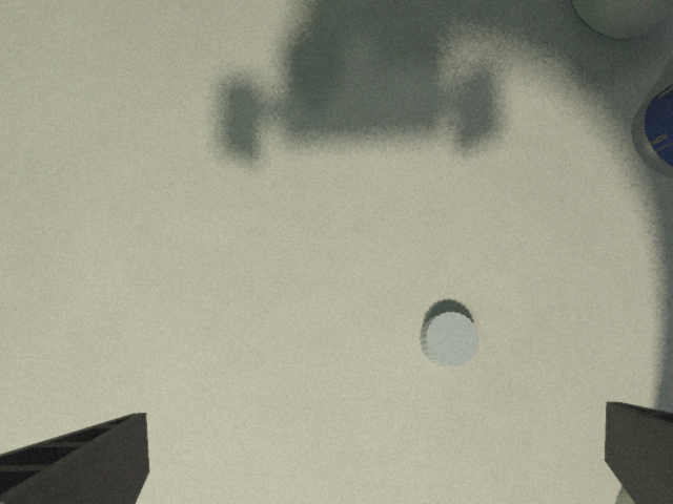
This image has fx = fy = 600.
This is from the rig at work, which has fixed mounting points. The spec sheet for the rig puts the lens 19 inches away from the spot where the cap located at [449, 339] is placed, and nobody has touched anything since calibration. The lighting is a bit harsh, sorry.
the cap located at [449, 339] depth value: 19 inches.
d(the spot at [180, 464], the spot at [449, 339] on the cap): 9.1 inches.
